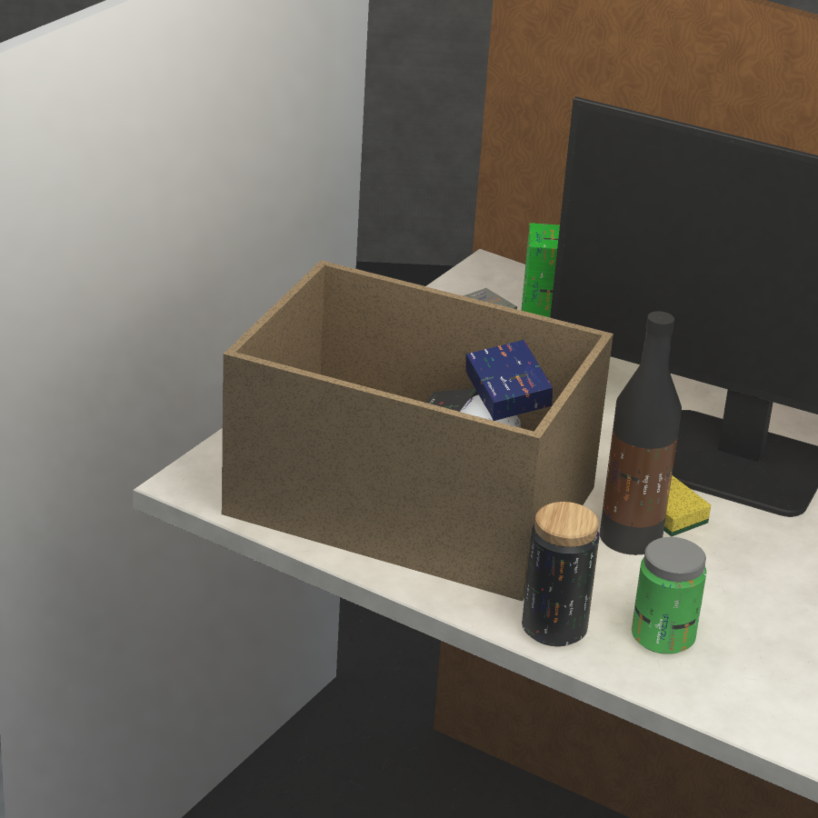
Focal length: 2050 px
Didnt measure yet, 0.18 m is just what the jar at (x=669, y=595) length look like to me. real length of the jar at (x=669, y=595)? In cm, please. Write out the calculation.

Distance ≈ 225.6 cm
Edge pixels: (661, 653), (678, 537)
Apparent span = √((678 − 661)² + (653 − 537)²) = 117 px
Actual span = distance × apparent span / focal length = 225.6 × 117 / 2050 = 12.9 cm
